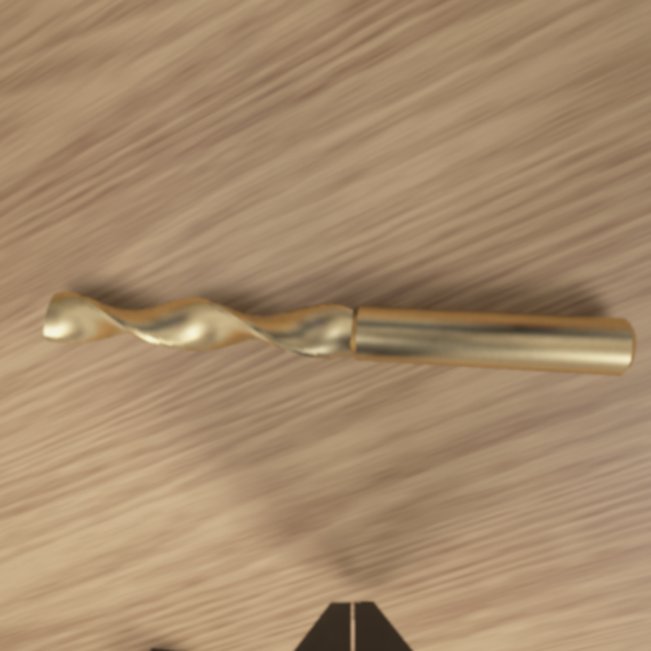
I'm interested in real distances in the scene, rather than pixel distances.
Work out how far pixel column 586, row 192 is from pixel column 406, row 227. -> Approximately 36 mm.
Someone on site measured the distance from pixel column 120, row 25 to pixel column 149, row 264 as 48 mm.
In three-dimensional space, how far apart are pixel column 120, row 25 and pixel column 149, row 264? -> 48 mm.
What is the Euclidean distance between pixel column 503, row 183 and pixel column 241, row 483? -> Approximately 95 mm.
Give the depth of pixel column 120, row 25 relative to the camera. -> Approximately 118 mm.
